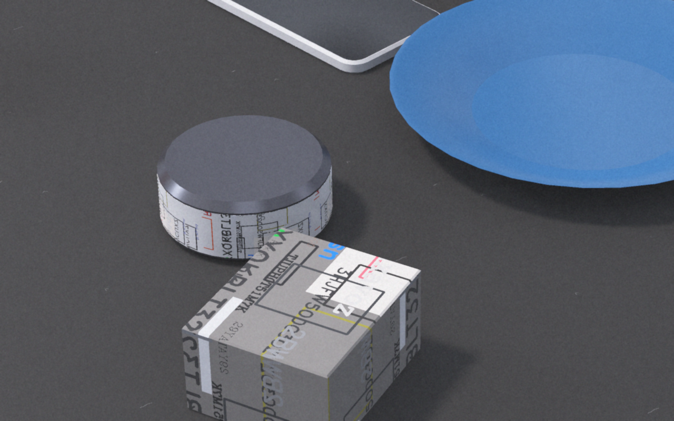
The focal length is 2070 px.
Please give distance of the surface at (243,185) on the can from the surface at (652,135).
about 22.7 cm
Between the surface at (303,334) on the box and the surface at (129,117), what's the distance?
about 27 cm
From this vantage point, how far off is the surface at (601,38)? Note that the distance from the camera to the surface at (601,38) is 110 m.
About 114.8 cm, going by the photo. Is 110 m a typo?
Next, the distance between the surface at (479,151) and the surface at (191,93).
about 17.2 cm
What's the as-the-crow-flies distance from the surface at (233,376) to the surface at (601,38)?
about 36.9 cm
